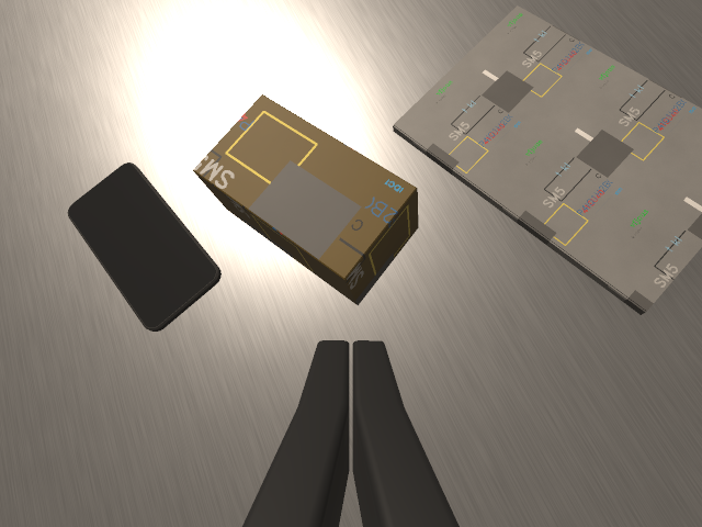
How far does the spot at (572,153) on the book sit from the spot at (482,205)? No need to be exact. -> 8 centimeters
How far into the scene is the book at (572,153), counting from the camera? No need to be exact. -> 39 centimeters
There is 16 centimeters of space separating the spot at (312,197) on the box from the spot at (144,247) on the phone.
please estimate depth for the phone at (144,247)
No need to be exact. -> 38 centimeters
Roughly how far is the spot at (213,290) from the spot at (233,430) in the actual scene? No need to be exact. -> 11 centimeters
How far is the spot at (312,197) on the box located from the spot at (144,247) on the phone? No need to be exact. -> 16 centimeters
